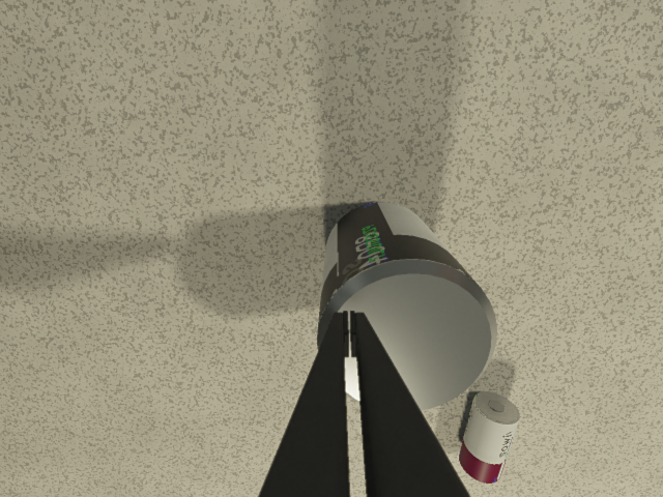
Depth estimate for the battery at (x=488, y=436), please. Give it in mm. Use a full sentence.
Measured from the camera, the battery at (x=488, y=436) is 259 mm away.

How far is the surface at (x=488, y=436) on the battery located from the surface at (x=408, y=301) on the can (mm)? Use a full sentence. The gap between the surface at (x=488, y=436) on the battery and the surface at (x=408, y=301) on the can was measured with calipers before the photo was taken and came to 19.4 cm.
The Euclidean distance from the surface at (x=488, y=436) on the battery to the surface at (x=408, y=301) on the can measures 194 mm.

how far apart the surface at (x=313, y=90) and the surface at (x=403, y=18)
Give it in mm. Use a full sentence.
The straight-line distance between the surface at (x=313, y=90) and the surface at (x=403, y=18) is 63 mm.

